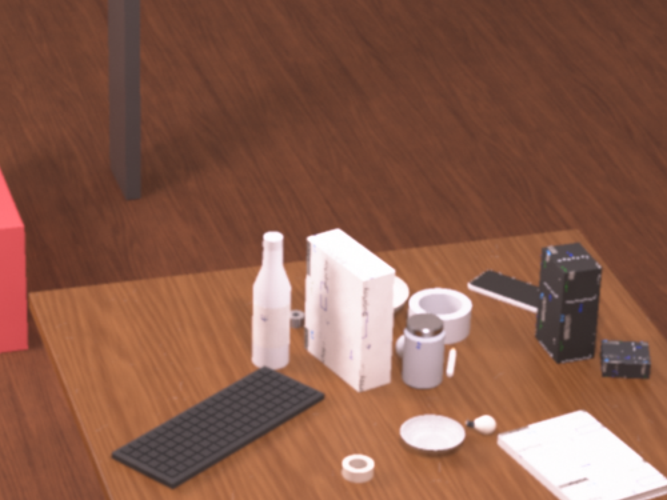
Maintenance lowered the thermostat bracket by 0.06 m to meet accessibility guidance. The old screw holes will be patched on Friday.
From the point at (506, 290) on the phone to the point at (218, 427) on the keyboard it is 0.68 m.
